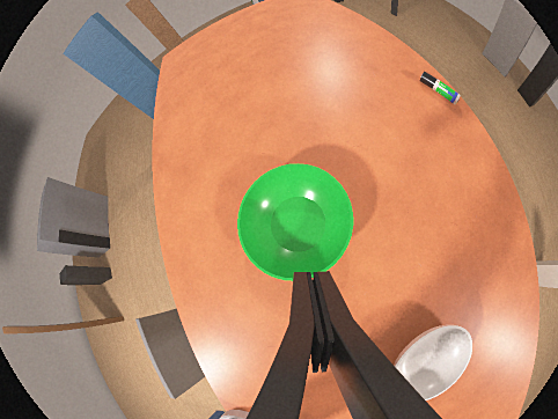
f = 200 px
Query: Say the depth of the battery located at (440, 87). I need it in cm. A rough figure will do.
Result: 18 cm
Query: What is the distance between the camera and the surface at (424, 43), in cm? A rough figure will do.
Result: 115 cm
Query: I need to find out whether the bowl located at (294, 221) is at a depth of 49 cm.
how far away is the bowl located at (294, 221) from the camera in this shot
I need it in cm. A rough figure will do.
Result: 22 cm
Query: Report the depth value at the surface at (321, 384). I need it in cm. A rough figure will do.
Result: 18 cm
